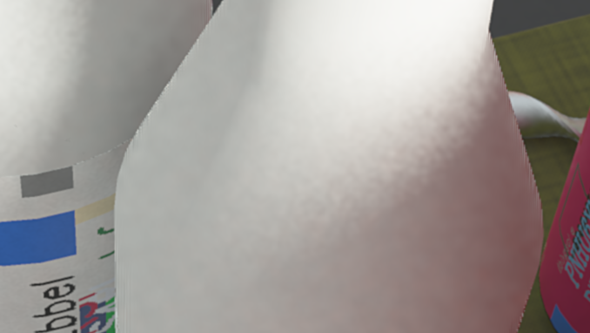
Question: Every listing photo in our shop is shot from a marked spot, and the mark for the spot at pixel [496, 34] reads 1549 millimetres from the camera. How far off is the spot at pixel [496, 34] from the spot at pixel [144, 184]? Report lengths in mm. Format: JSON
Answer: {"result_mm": 1323}

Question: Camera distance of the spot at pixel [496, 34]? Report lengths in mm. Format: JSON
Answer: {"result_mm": 1549}

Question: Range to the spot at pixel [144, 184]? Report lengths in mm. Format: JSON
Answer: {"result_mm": 245}

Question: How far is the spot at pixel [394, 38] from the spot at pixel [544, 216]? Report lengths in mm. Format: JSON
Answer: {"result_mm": 231}

